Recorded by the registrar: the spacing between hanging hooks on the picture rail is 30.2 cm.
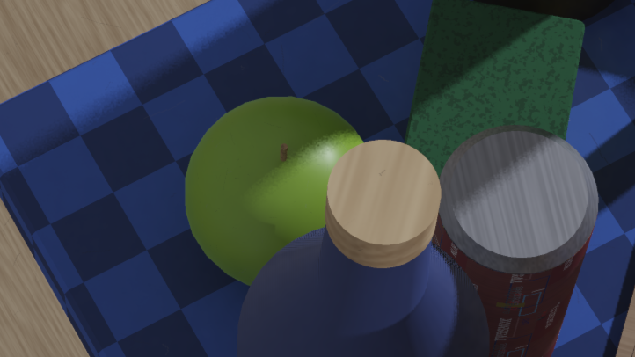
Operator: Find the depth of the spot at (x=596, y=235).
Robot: 107 cm
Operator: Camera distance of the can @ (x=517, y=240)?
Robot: 92.4 cm
